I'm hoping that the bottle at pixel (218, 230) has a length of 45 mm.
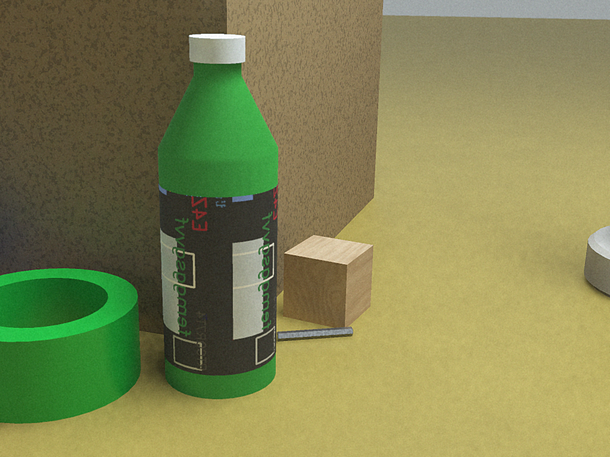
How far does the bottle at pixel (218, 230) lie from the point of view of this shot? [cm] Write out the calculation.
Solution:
True size ≈ 20.2 cm
Edges: (218, 34), (218, 398)
Size in pixels = 398 - 34 = 364 px
Focal length ≈ 820 px
Depth = focal length · true size / size in pixels = 820 · 20.2 / 364 = 45.5 cm
